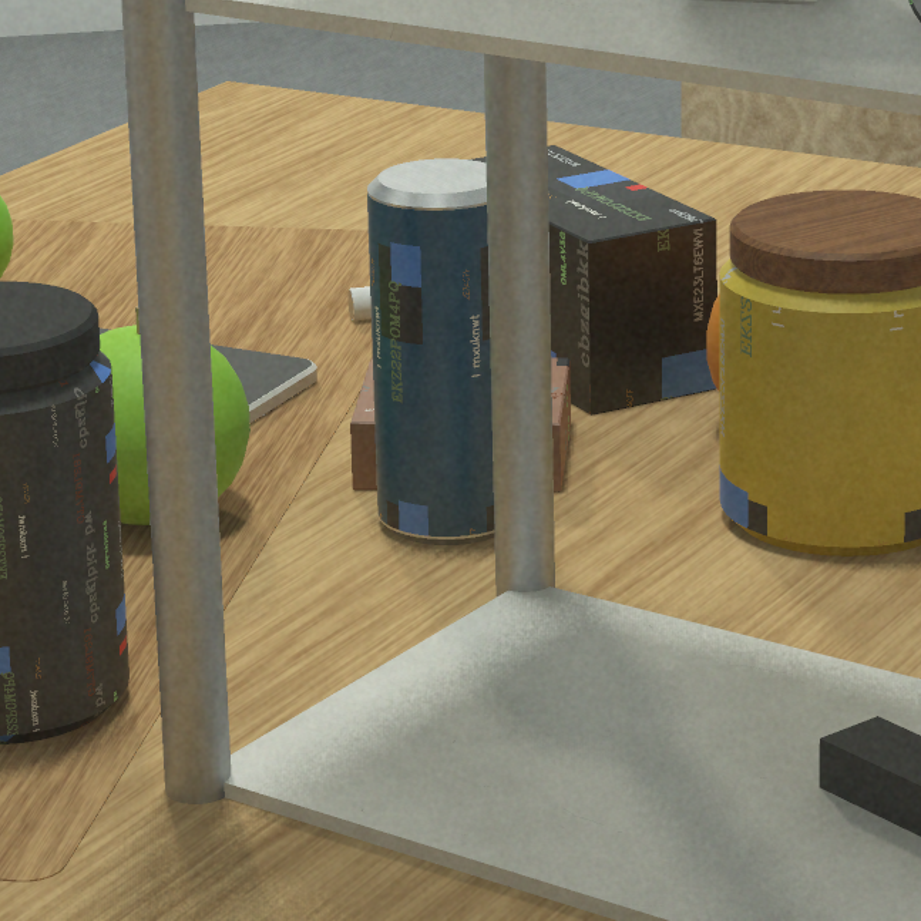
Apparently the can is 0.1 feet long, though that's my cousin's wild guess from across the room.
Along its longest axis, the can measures 0.5 feet.
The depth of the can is 4.1 feet.
